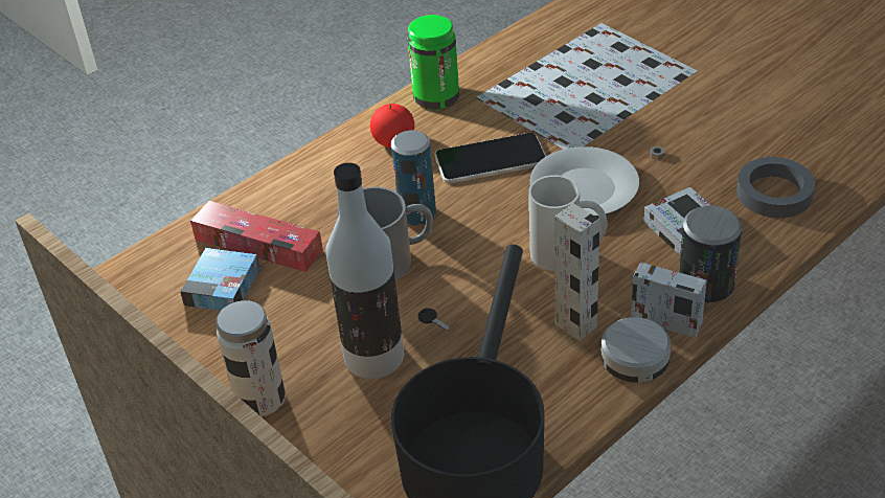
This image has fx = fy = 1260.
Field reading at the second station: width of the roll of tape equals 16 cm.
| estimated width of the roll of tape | 16 cm. |
